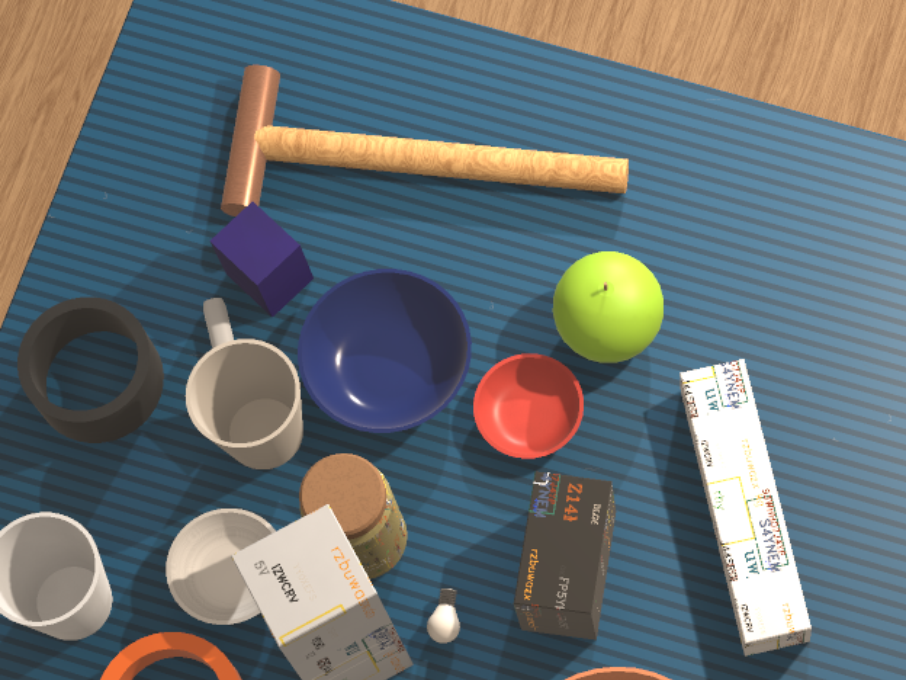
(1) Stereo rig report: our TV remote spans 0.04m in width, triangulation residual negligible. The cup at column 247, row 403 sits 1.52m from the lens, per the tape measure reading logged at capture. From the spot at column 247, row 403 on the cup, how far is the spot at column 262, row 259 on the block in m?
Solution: 0.09m.
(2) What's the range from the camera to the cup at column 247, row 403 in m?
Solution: 1.52m.
